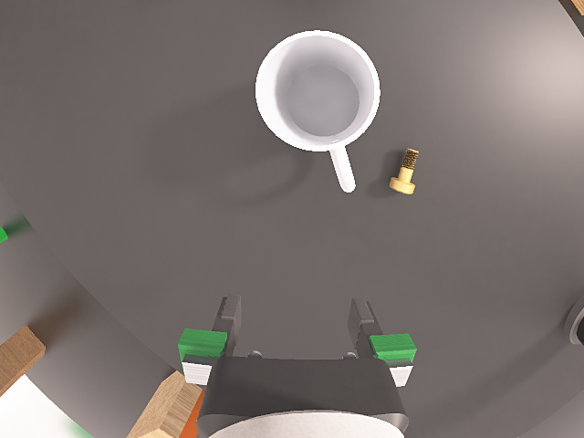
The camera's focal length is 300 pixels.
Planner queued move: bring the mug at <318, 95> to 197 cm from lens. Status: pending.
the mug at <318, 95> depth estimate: 24.6 cm.
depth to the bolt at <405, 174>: 24.6 cm.
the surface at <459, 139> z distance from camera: 24.3 cm.
